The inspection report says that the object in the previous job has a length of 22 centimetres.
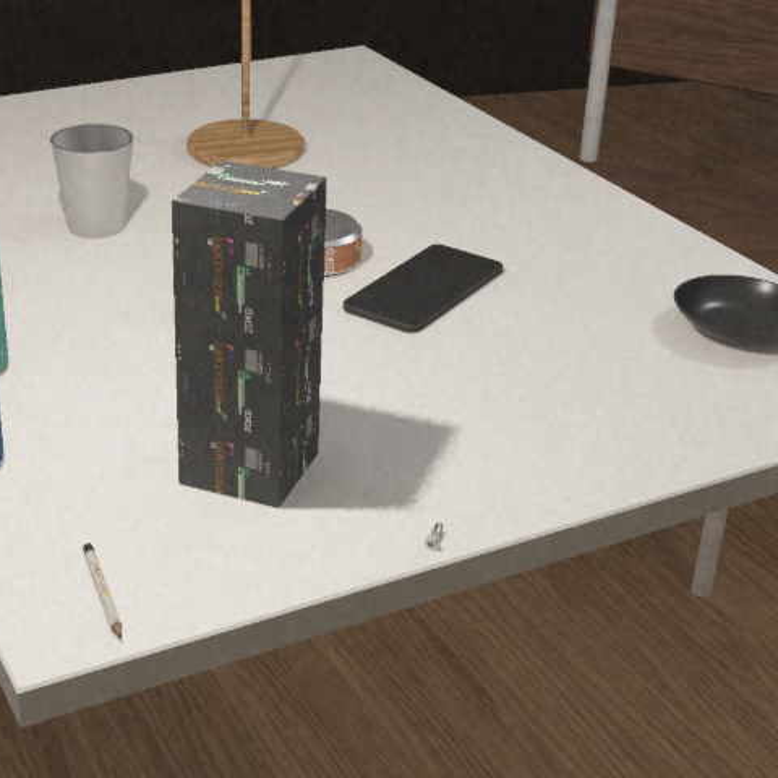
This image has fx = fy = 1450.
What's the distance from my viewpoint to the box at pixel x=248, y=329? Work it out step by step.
Physical size ≈ 22.6 cm
Edges: (240, 498), (250, 166)
Size in the image = √((250 − 240)² + (498 − 166)²) = 332 px
Distance = focal length × physical size ÷ size in the image = 1450 × 22.6 ÷ 332 = 98.7 cm
